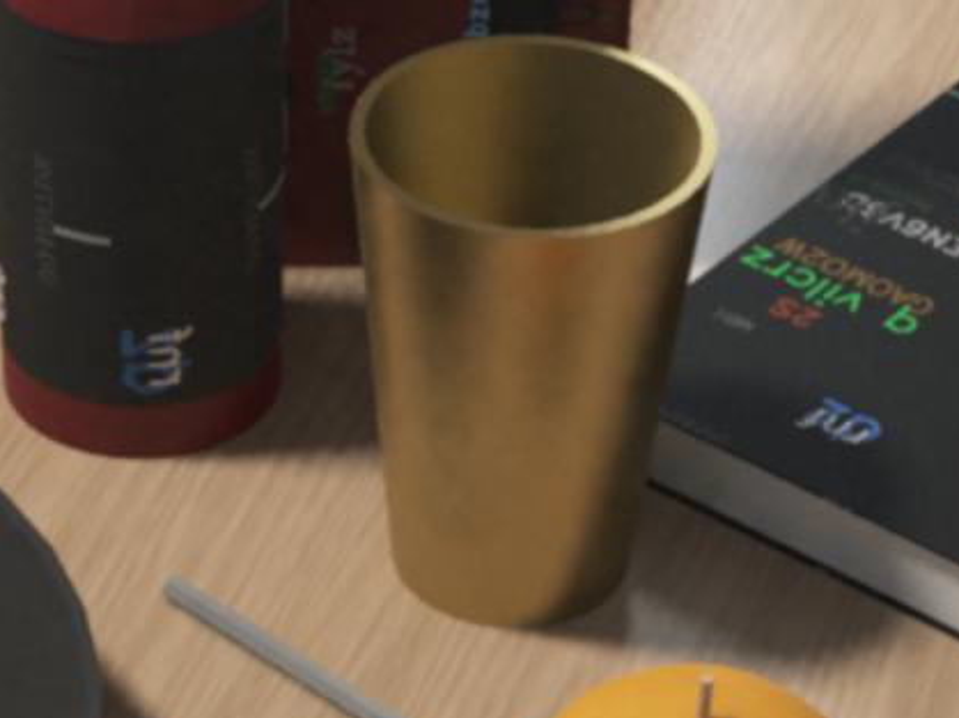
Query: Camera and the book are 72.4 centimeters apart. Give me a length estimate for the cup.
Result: 9.7 centimeters
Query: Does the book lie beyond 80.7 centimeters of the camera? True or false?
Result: false
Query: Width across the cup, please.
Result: 5 centimeters
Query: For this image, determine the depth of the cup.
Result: 64.3 centimeters
